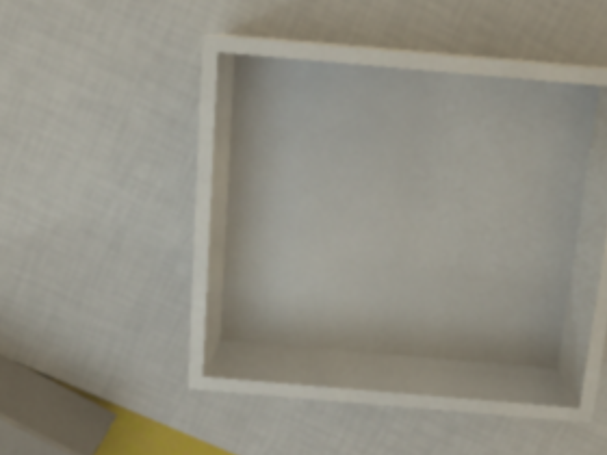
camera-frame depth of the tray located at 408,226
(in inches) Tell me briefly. 11.4 in from the camera.
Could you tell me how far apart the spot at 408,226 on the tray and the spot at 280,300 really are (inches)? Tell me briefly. Around 2 in.
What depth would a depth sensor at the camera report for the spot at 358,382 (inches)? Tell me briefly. I'd say 10.8 in.
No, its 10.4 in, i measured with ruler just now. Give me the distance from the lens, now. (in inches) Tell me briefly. That's given as 10.4 in.
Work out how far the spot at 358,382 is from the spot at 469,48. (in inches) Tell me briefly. 4.2 in
